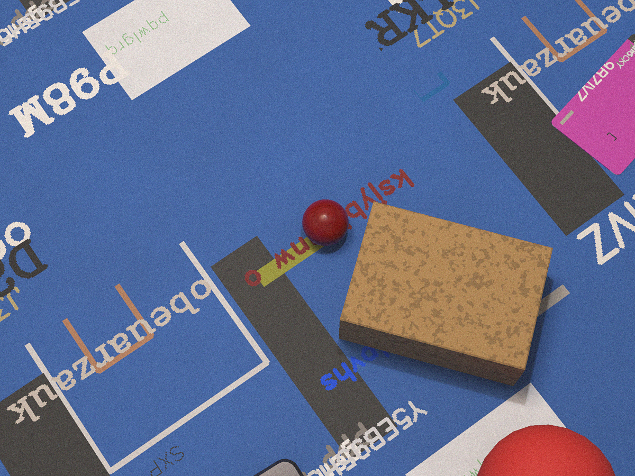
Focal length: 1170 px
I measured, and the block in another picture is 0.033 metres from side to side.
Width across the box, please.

0.104 metres

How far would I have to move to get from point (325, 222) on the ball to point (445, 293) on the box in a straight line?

0.084 metres

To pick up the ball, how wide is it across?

0.027 metres

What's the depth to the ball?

0.684 metres

